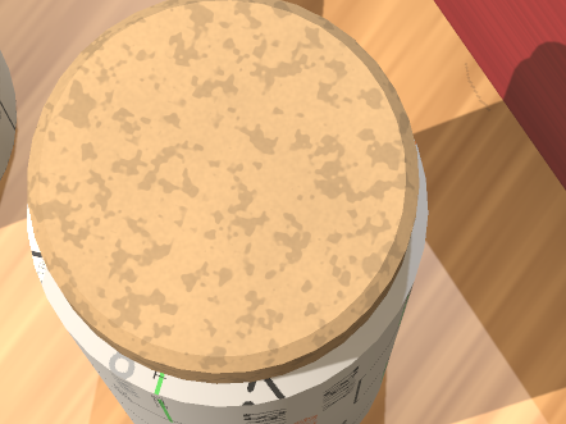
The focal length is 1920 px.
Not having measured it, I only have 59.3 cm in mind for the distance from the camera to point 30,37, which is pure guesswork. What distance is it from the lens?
43.5 cm
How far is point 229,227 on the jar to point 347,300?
1.9 cm
